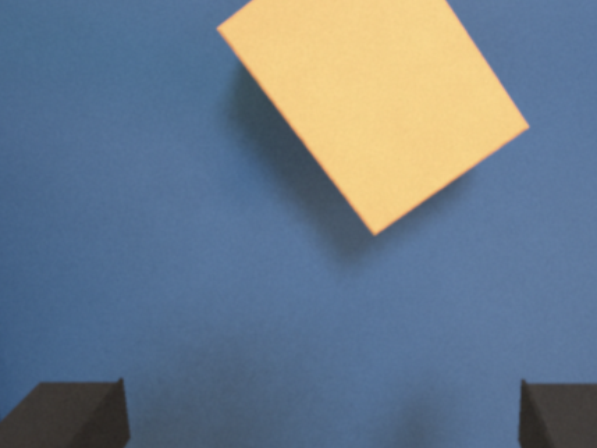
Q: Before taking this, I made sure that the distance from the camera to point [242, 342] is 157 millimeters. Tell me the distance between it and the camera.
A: 157 millimeters.
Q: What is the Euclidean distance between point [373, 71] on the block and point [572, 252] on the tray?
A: 78 millimeters.
